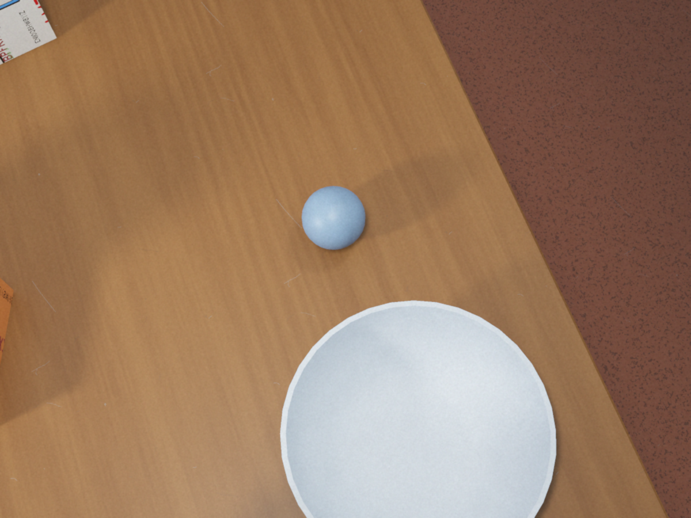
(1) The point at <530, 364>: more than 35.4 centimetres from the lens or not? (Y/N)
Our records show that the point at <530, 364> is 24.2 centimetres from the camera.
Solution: N
